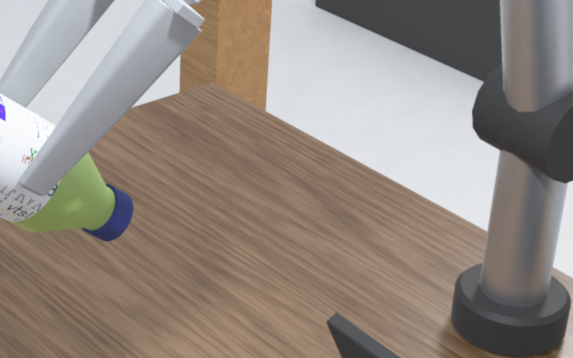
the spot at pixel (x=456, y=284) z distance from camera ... 105 cm
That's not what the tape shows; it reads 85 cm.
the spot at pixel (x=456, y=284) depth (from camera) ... 85 cm
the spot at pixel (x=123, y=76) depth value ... 54 cm
